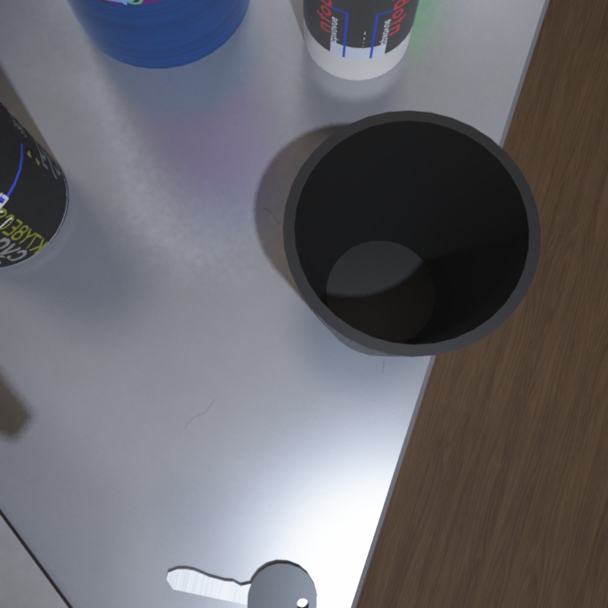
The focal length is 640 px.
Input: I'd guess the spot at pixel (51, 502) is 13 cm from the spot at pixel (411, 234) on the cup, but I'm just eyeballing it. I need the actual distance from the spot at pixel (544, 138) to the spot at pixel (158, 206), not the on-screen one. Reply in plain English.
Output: A straight line from the spot at pixel (544, 138) to the spot at pixel (158, 206) would be 89.8 cm long.
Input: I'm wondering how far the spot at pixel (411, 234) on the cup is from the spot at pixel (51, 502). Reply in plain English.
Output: A string stretched from the spot at pixel (411, 234) on the cup to the spot at pixel (51, 502) would measure 16.1 cm.
